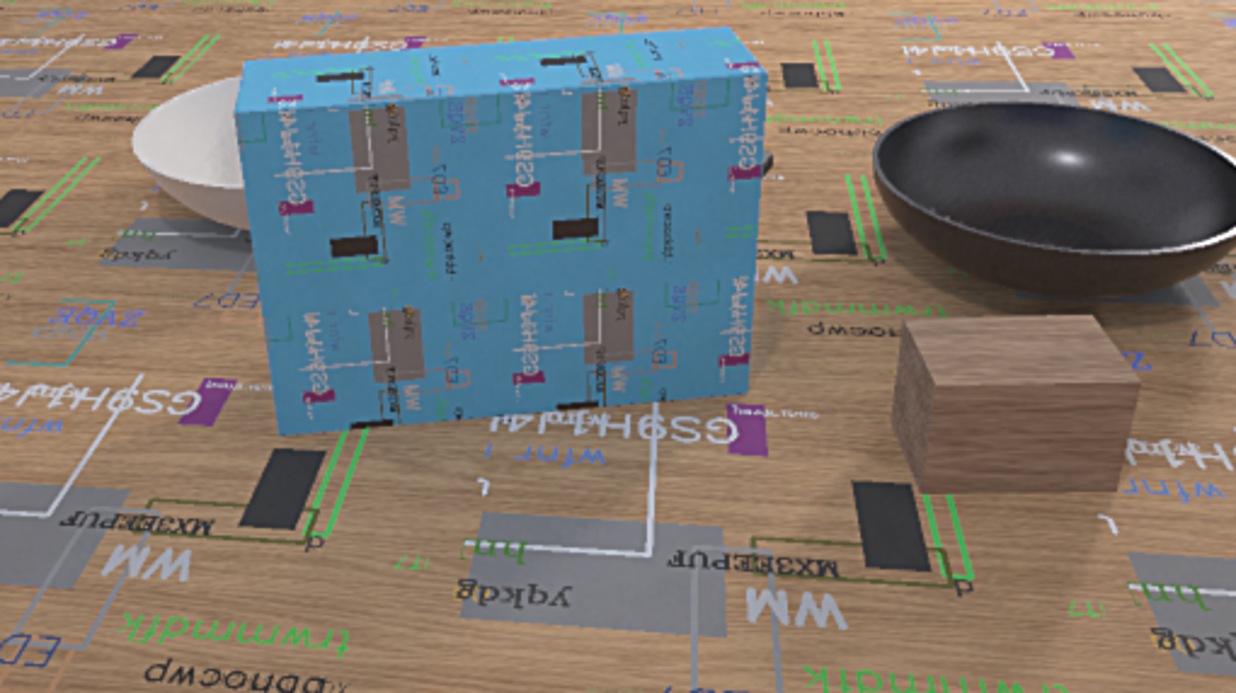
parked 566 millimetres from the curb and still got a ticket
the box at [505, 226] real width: 219 millimetres.
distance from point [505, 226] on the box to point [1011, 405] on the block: 218 millimetres.
